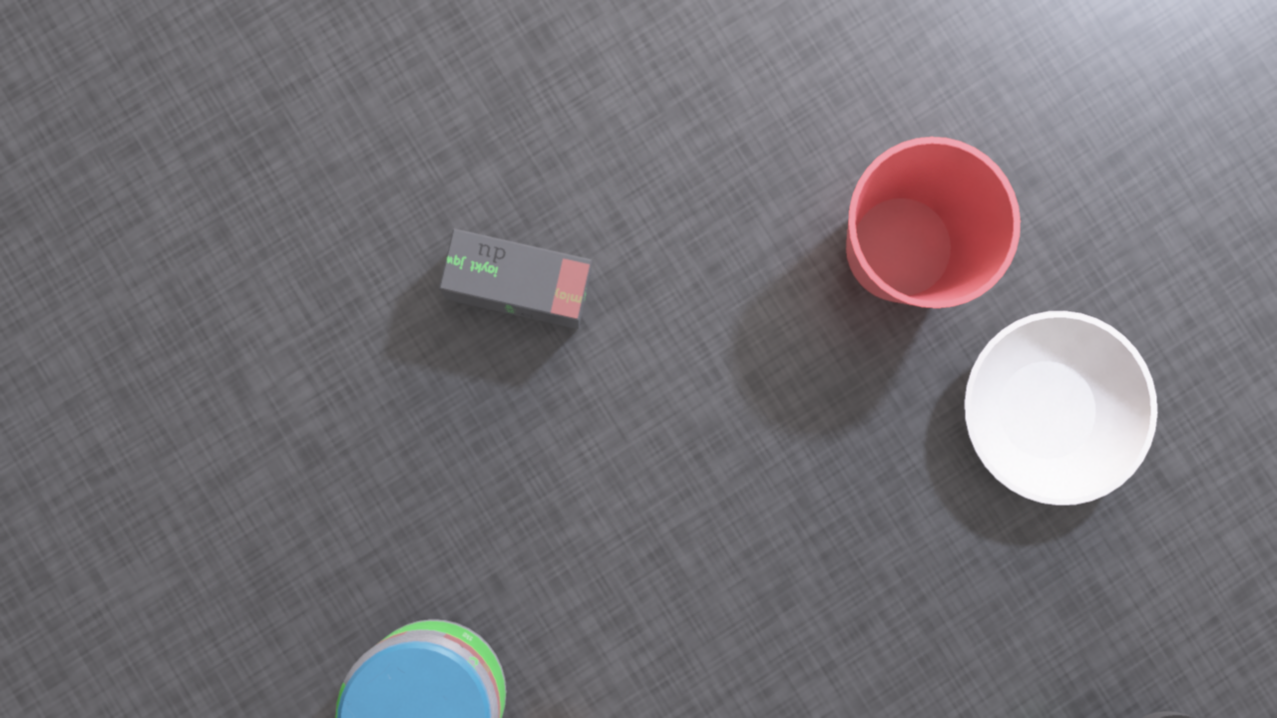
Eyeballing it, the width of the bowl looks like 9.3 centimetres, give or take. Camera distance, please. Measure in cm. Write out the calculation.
True size ≈ 10.0 cm
Endpoints: (975, 364), (1147, 450)
Apparent size = sqrt((1147 - 975)^2 + (450 - 364)^2) = 192 px
Focal length ≈ 1690 px
Depth = focal length * true size / apparent size = 1690 * 10.0 / 192 = 88.0 cm
